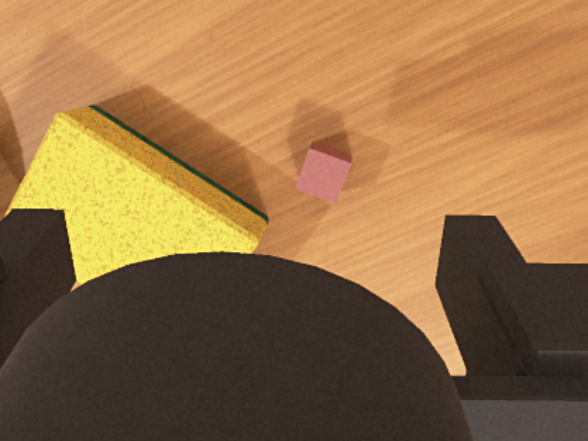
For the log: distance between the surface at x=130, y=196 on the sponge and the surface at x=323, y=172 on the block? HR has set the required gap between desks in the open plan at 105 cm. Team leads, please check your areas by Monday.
8 cm
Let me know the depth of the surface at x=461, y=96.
25 cm
